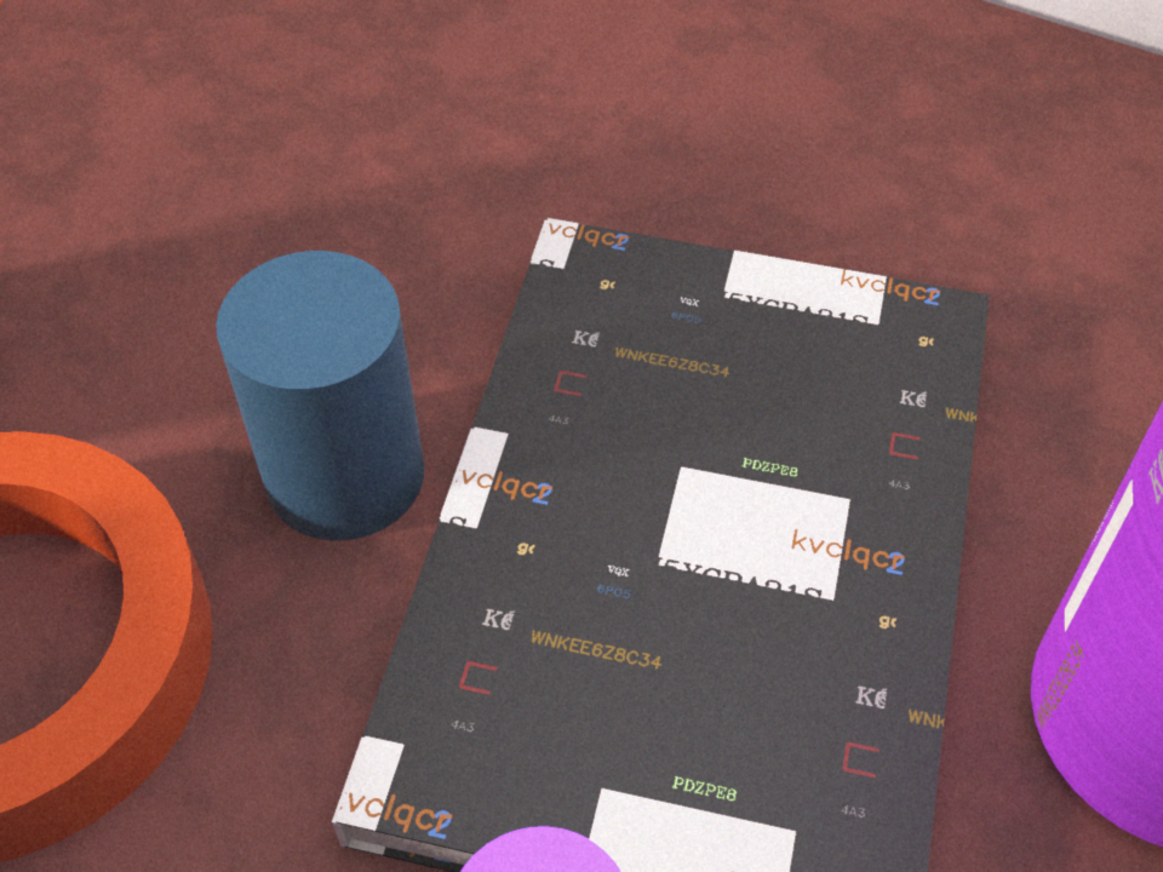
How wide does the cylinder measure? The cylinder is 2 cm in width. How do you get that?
Physical span ≈ 2.0 cm, as given
There's nothing to calculate: the width is 2.0 cm.
